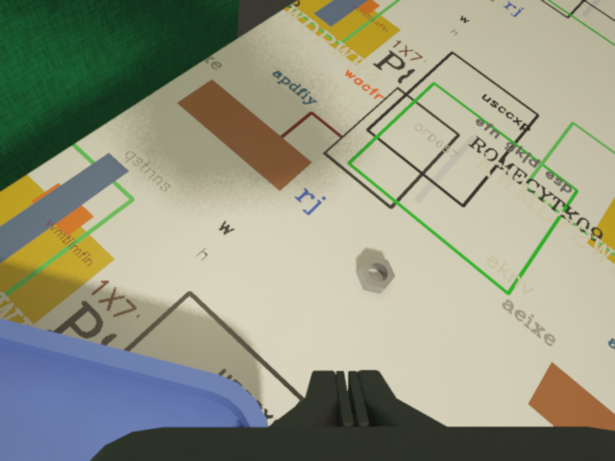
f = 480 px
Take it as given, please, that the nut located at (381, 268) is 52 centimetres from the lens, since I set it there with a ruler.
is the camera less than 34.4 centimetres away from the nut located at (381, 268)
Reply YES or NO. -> NO
